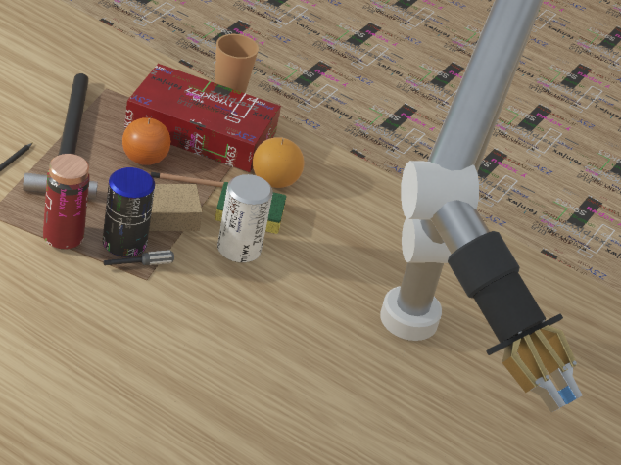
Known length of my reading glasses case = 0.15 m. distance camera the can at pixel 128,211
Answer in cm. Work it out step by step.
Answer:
Real span ≈ 6.3 cm
Edges: (106, 209), (149, 215)
Apparent span = sqrt((149 - 106)^2 + (215 - 209)^2) = 43 px
Focal length ≈ 1480 px
Depth = focal length * real span / apparent span = 1480 * 6.3 / 43 = 216.8 cm
